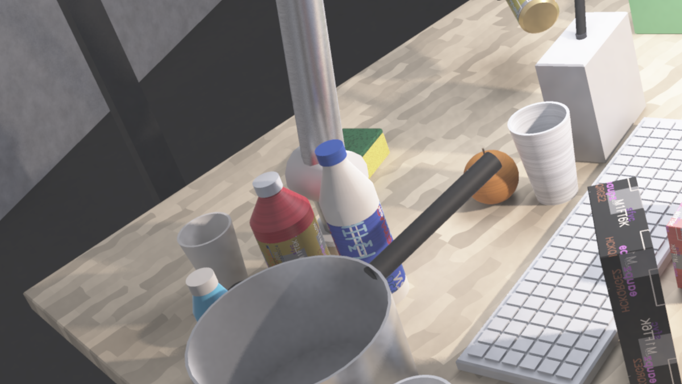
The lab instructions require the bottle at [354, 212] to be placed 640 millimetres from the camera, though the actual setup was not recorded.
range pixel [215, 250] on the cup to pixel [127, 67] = 1517 millimetres
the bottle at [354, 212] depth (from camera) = 1123 millimetres
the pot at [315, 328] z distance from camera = 1146 millimetres
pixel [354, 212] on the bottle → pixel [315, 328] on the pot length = 128 millimetres
